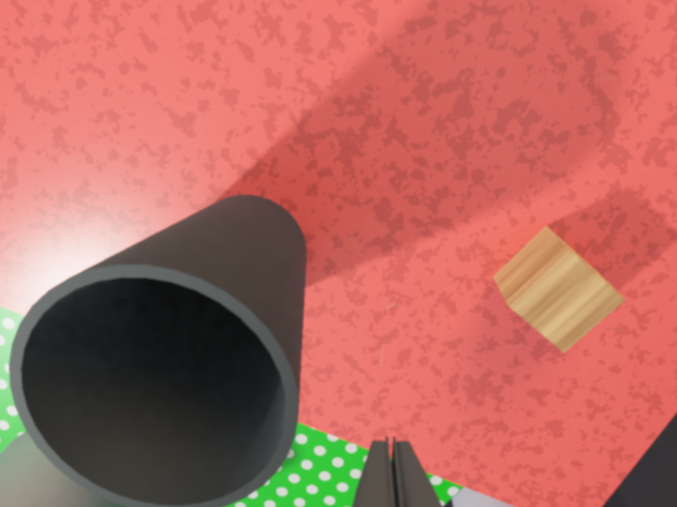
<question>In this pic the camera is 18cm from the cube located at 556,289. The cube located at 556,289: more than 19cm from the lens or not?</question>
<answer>No</answer>
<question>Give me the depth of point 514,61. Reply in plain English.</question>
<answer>The camera is 18.2cm from point 514,61.</answer>
